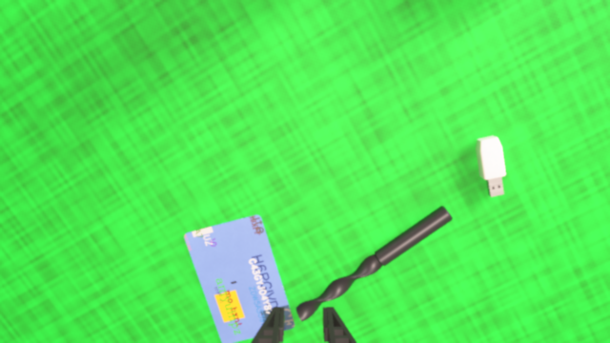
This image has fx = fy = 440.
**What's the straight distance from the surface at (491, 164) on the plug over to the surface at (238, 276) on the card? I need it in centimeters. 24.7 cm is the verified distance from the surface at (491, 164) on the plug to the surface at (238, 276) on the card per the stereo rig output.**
24.7 cm

